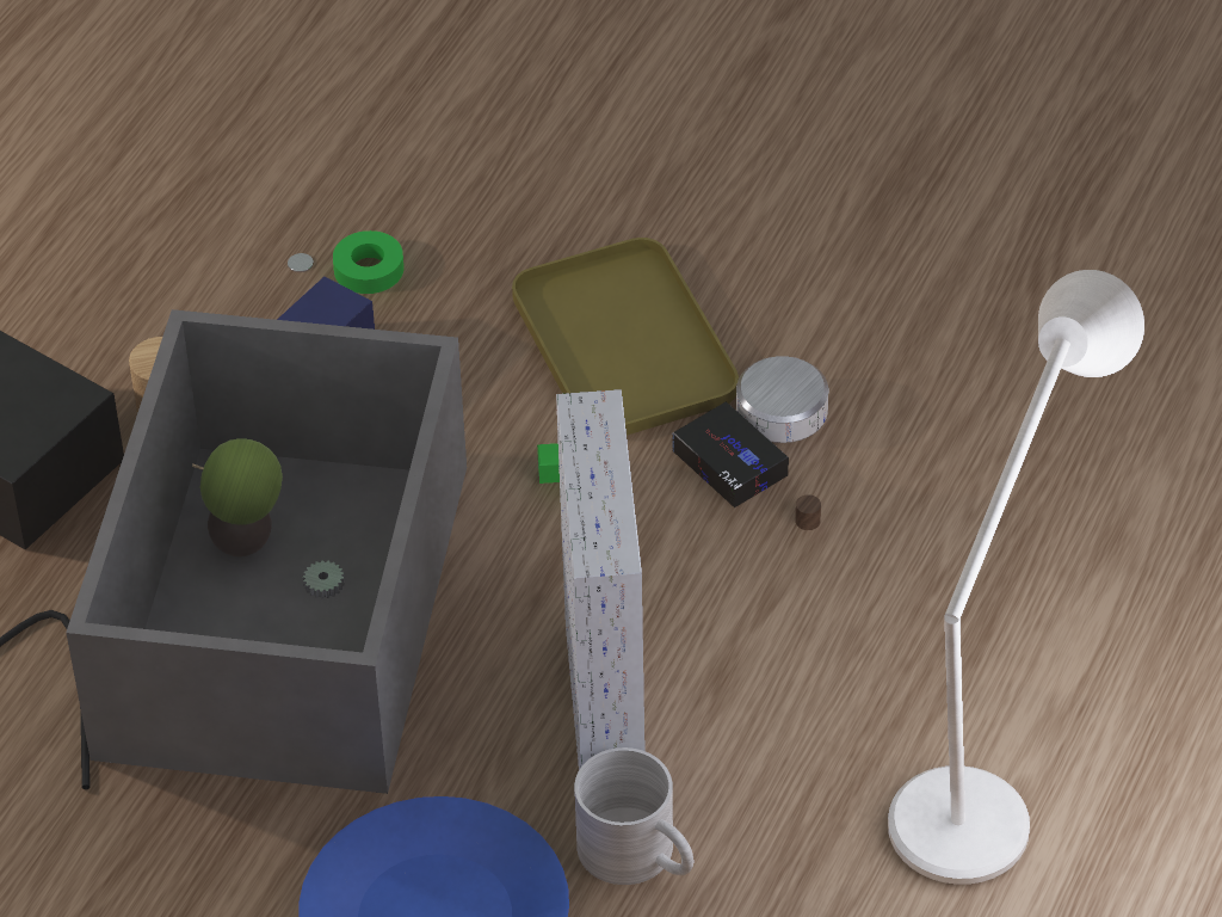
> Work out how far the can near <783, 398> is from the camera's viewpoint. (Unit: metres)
3.48 m
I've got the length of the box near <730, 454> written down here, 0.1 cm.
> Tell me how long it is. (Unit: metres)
I think there's been a mix-up: it looks like 0.1 m, not 0.1 cm.
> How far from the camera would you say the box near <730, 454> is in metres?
3.45 m
